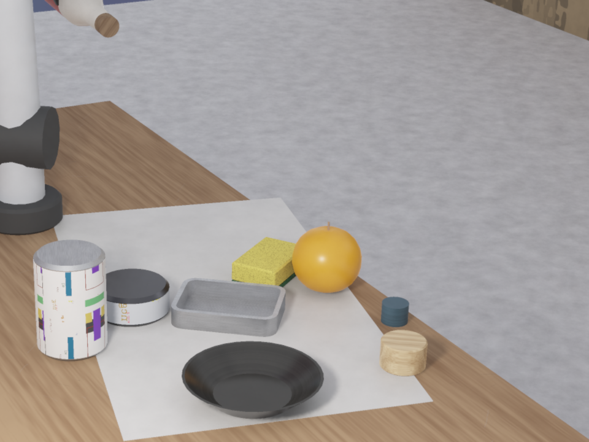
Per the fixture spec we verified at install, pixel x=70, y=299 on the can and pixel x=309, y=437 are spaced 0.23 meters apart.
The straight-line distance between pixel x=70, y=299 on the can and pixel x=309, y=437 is 0.23 meters.
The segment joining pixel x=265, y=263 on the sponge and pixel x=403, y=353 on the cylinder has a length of 0.2 meters.
